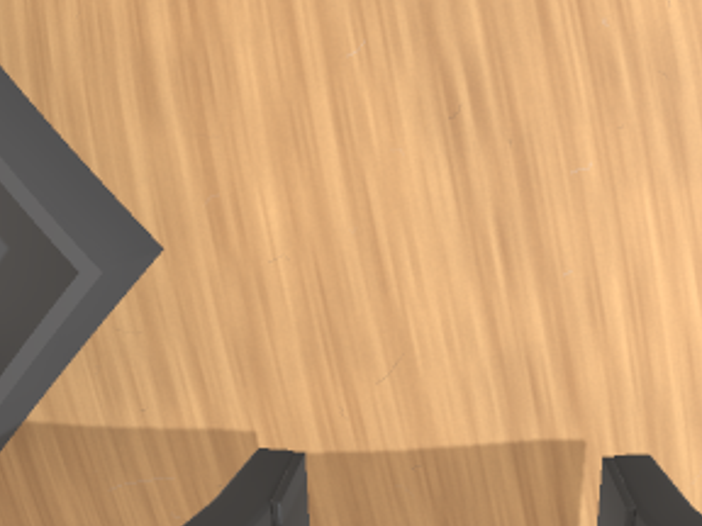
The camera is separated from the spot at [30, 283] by 6.6 inches.
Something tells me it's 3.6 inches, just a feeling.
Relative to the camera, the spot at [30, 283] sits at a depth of 6.6 inches.
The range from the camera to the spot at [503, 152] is 6 inches.
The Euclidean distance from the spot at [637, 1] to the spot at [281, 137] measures 3.2 inches.
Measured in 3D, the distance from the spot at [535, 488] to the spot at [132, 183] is 4.4 inches.
